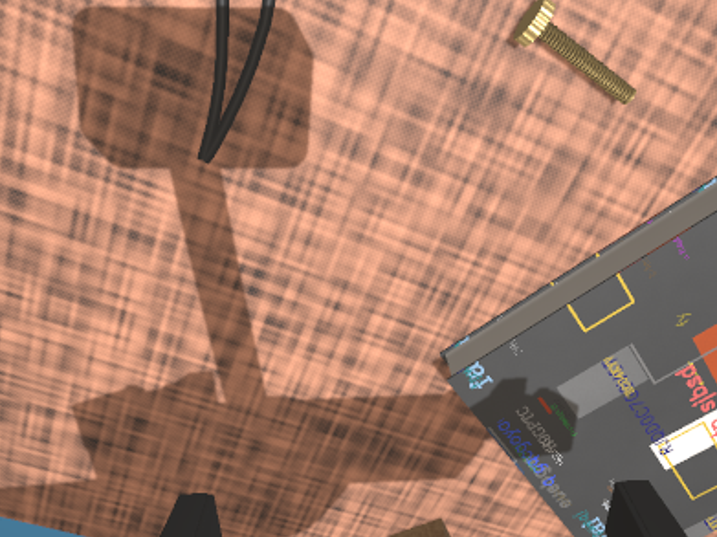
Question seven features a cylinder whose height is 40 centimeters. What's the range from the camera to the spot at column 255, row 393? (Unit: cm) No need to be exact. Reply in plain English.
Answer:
Roughly 25 centimeters from the viewpoint.
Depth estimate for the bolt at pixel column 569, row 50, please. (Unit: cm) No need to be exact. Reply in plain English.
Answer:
Somewhere near 20 centimeters.
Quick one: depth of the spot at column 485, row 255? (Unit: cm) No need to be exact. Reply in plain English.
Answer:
23 centimeters.
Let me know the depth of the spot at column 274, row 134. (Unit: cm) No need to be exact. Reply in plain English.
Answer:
Looks like 21 centimeters.
